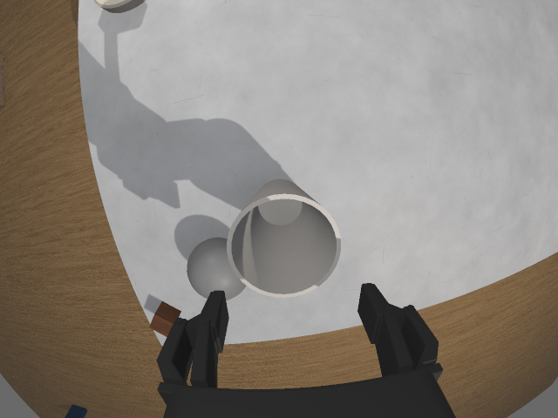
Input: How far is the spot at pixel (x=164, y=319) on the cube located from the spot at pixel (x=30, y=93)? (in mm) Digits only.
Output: 1565
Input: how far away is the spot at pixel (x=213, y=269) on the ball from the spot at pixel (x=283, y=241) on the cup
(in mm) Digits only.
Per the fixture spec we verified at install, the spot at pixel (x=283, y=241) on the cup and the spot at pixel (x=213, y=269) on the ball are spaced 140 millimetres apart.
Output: 140
